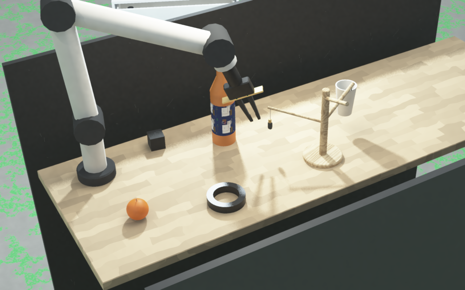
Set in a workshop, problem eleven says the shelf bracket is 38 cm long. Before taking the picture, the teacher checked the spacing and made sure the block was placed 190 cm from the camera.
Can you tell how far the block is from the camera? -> 190 cm.
